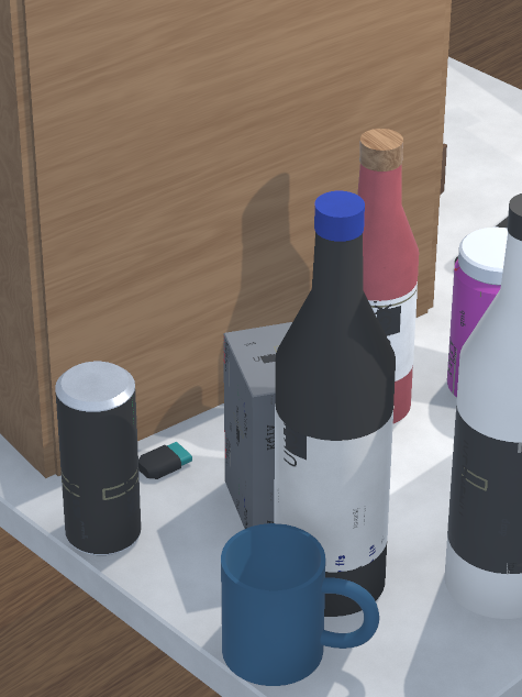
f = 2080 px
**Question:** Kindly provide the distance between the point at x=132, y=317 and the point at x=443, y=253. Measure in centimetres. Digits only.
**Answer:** 37

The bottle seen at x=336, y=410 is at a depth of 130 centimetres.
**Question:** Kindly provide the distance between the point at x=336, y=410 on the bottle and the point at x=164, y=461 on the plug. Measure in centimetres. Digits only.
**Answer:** 25

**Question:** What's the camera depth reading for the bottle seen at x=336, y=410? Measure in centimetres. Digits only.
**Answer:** 130

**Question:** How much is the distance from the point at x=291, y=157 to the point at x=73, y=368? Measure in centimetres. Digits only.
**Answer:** 24

